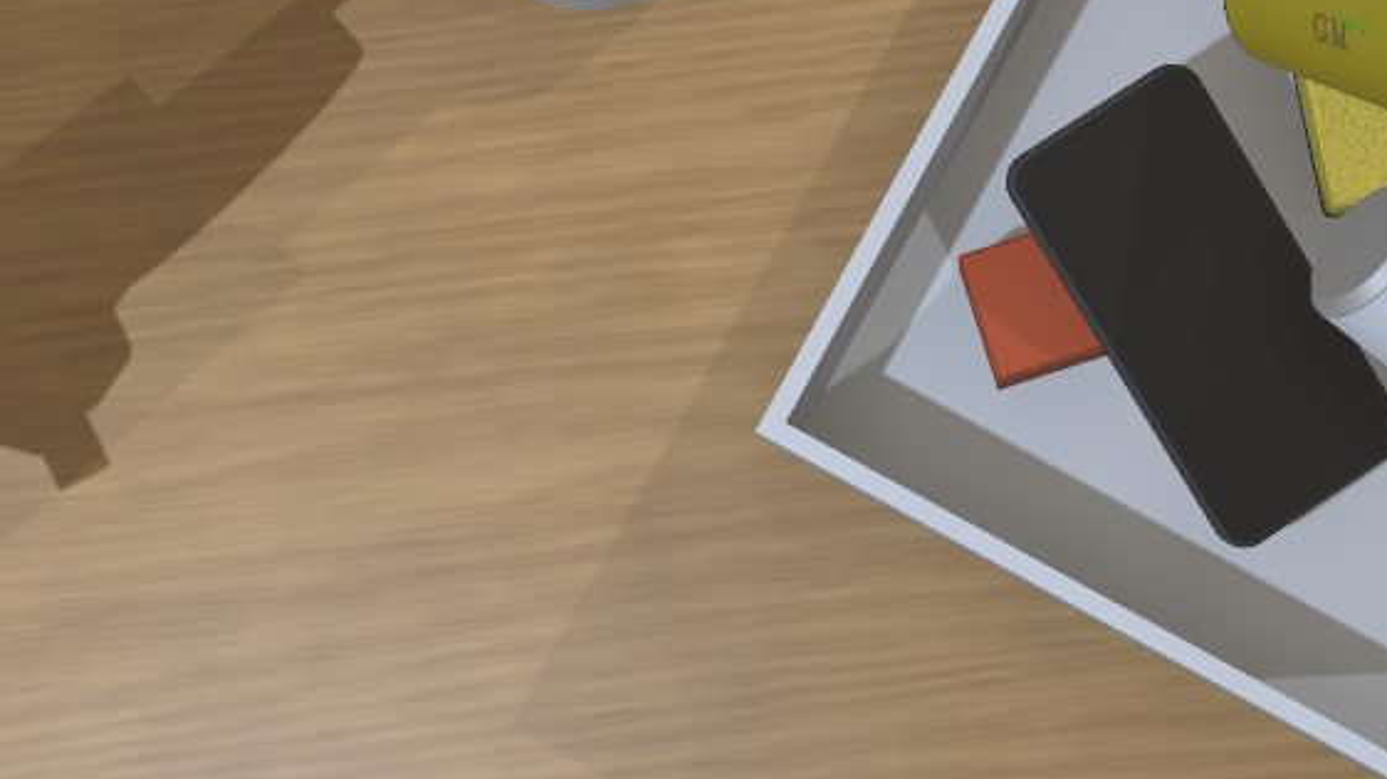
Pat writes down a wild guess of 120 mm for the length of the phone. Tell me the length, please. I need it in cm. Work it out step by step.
Distance from the camera: about 95.5 cm
Opposite edges: (1088, 112), (1325, 498)
Span in pixels = sqrt((1325 - 1088)^2 + (498 - 112)^2) = 453 px
Focal length: about 2830 px
Real span = distance from the camera * span in pixels / focal length = 95.5 * 453 / 2830 = 15.3 cm
